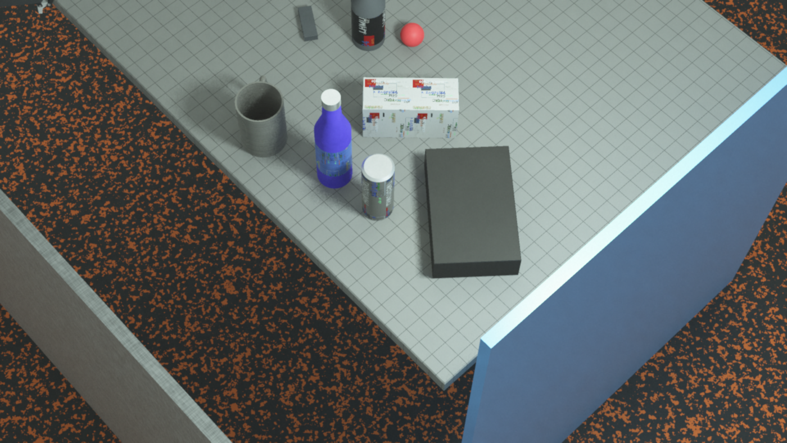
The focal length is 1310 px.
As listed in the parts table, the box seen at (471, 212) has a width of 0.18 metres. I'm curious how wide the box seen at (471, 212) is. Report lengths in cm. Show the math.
Real size = 18.0 cm (given)
So the width is 18.0 cm.
